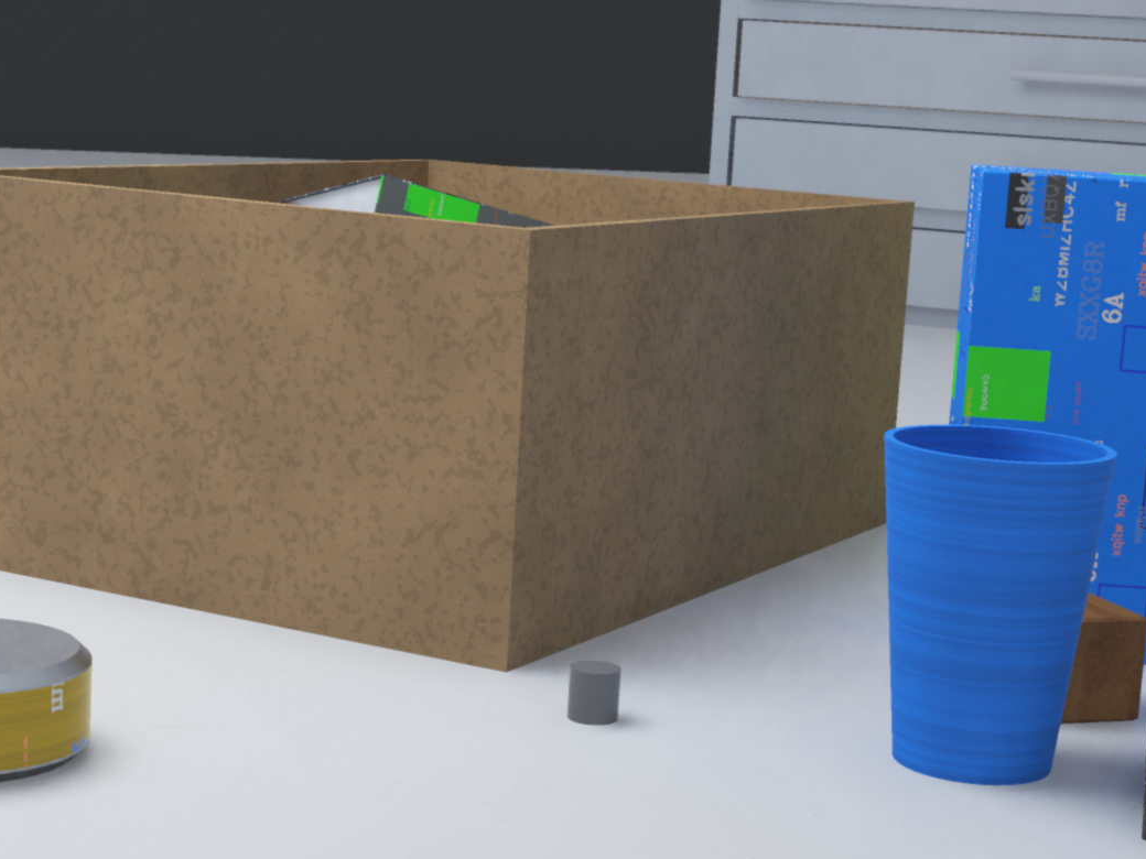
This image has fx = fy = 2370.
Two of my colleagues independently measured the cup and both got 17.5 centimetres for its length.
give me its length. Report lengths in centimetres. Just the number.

17.5

